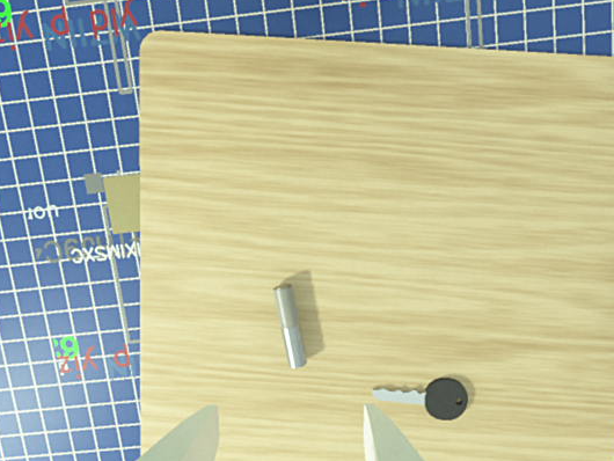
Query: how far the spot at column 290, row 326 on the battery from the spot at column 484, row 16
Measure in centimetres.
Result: That's roughly 18.4 cm.
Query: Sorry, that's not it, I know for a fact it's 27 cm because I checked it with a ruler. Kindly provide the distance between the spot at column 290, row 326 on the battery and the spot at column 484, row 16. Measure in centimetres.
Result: From what you told me, 27 cm.
